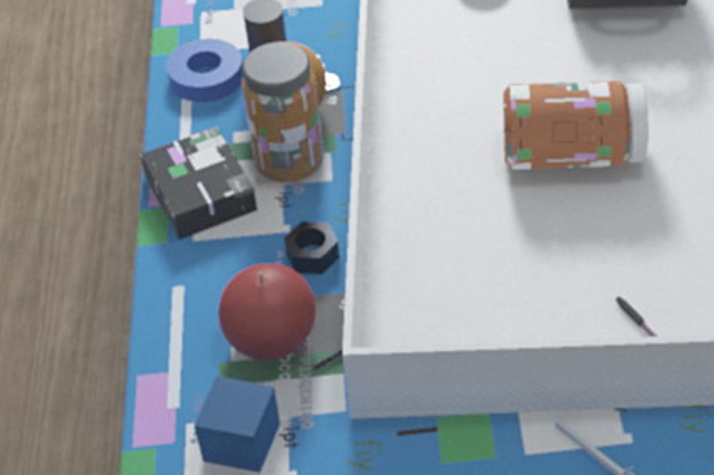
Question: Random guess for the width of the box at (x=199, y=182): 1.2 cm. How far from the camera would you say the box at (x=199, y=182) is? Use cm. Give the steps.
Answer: Real size ≈ 7.2 cm
Endpoints: (157, 198), (239, 166)
Size in the image = √((239 − 157)² + (198 − 166)²) = 88 px
Focal length ≈ 1510 px
Depth = focal length × real size / size in the image = 1510 × 7.2 / 88 = 123.5 cm
